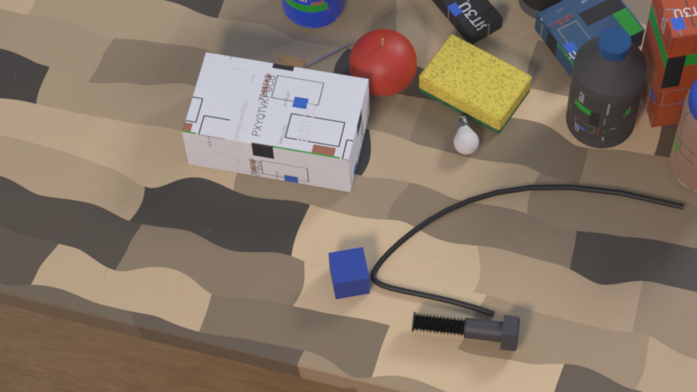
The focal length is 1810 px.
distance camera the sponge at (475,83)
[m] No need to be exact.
1.8 metres
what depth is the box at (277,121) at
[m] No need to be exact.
1.7 metres
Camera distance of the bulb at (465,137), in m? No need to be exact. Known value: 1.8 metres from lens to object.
1.8 metres
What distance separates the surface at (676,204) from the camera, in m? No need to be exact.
1.8 metres
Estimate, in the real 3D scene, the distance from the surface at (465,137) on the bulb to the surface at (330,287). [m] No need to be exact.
0.2 metres
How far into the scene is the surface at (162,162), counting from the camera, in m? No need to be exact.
1.8 metres
